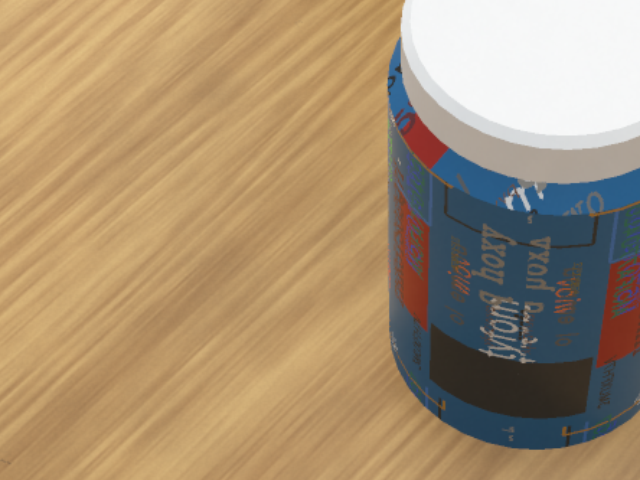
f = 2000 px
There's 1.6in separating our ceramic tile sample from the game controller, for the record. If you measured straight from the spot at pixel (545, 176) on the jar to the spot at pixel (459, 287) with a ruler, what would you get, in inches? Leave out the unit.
1.8
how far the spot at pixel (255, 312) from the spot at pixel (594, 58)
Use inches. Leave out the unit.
5.7
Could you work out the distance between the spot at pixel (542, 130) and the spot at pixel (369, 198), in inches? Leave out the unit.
5.8
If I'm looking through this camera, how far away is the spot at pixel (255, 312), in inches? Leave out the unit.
20.6
